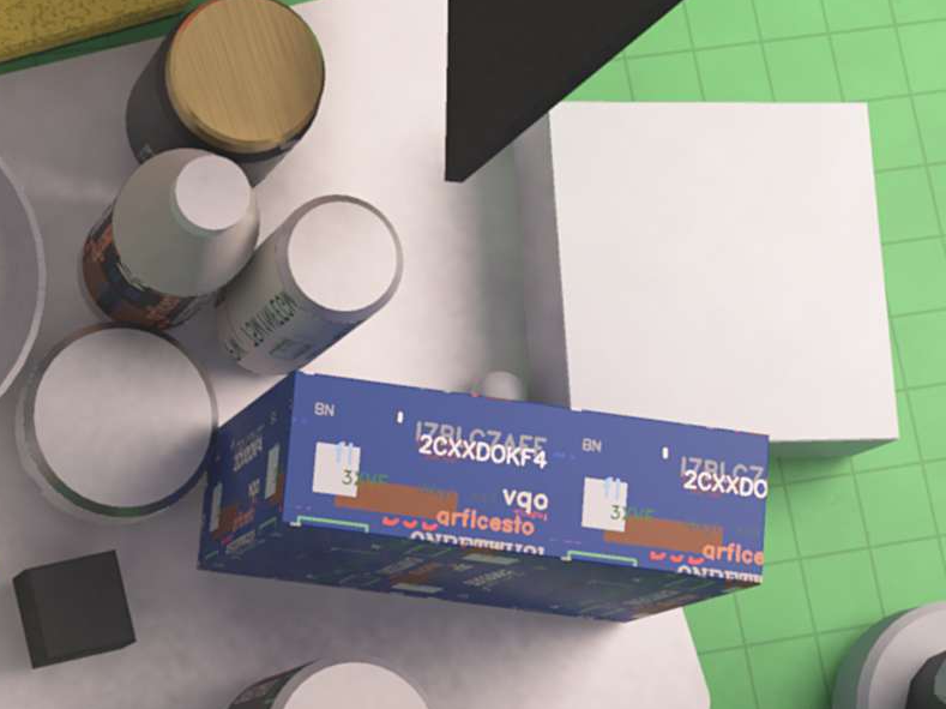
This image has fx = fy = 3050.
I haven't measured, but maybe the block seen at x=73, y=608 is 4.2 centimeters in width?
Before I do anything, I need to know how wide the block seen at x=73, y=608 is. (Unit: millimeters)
44 mm
